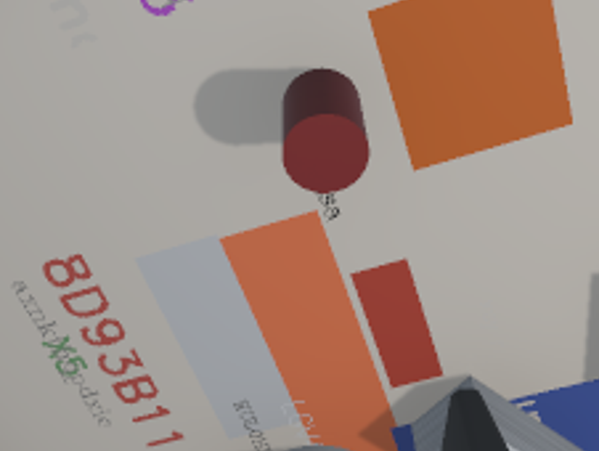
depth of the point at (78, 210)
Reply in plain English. Maybe 9.8 inches.
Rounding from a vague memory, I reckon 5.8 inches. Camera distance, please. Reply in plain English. Maybe 9.8 inches.
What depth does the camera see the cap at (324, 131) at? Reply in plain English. Looks like 8 inches.
